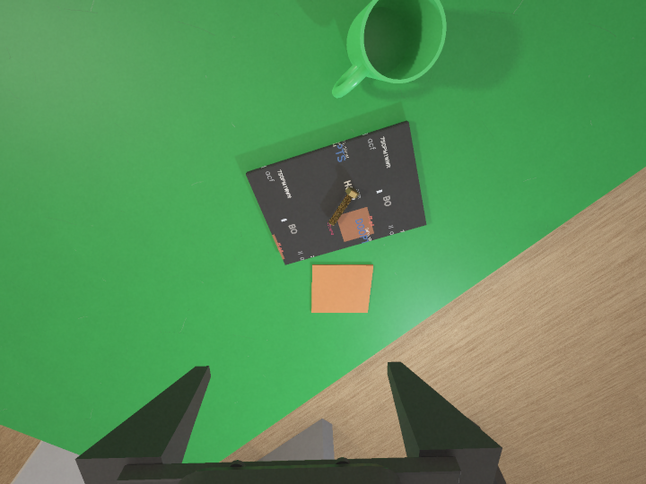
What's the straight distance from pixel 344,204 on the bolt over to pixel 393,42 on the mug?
19 cm
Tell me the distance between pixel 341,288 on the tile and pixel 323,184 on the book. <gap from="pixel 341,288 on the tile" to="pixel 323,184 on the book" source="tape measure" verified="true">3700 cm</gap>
I think there's been a mix-up: it looks like 17.6 cm, not 3700 cm.
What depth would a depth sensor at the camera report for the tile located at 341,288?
51.7 cm
